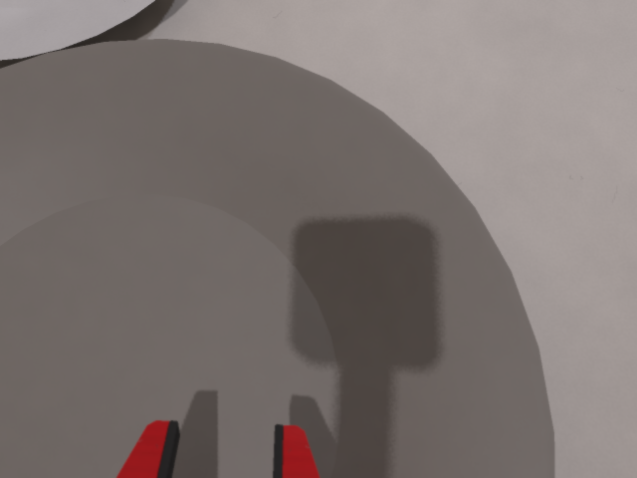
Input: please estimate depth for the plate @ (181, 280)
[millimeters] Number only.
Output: 156
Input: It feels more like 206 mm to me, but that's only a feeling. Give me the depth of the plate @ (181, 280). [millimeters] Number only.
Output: 156
